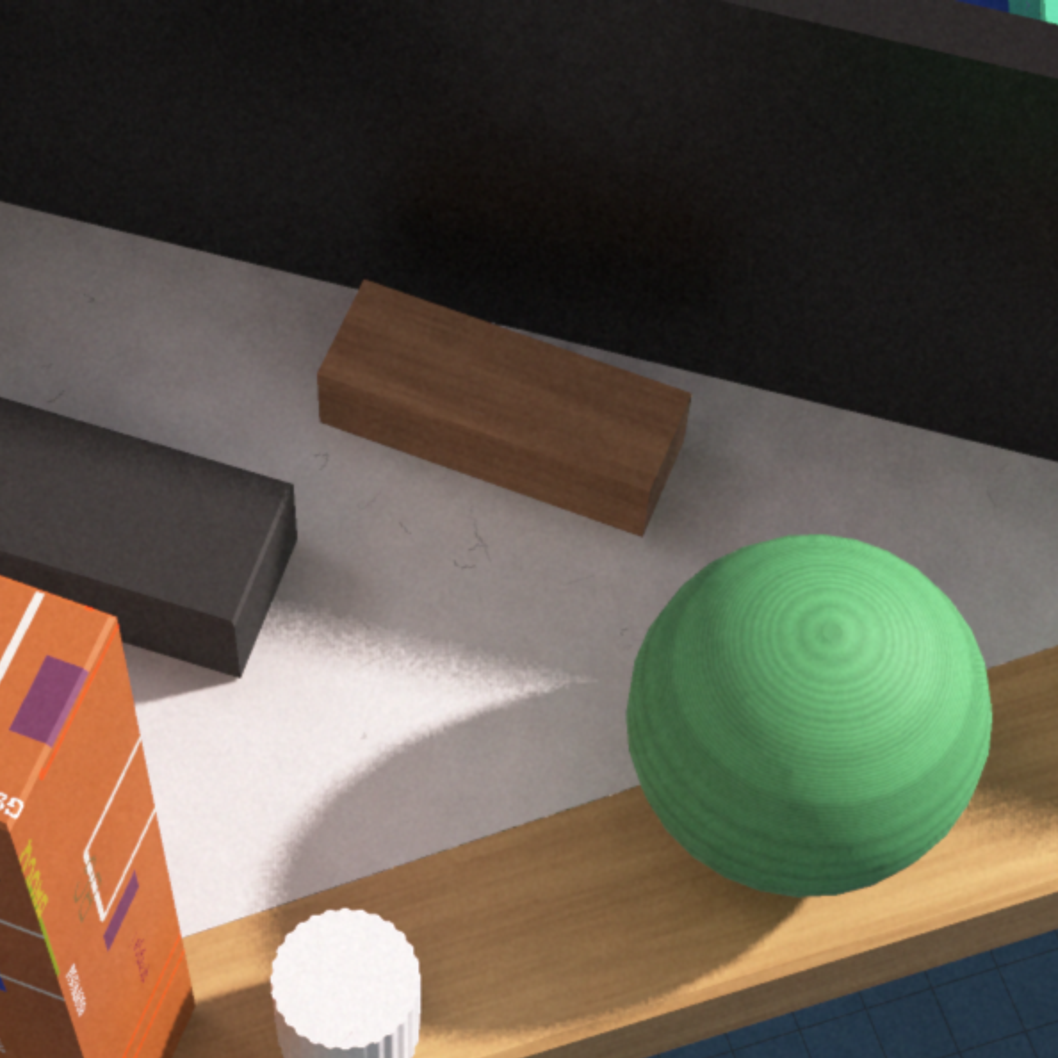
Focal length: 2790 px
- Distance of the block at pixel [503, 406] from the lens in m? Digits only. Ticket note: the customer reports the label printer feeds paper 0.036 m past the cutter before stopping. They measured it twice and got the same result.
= 0.587
